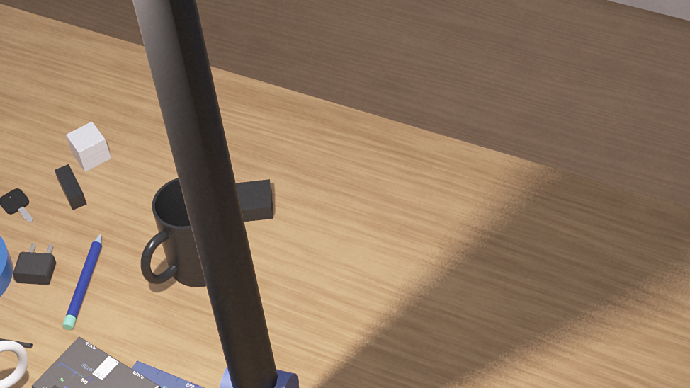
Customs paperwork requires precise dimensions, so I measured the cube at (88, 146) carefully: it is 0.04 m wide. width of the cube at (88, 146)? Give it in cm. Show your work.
Physical size = 4.0 cm (from the question)
No estimate is needed, so the answer is 4.0 cm.
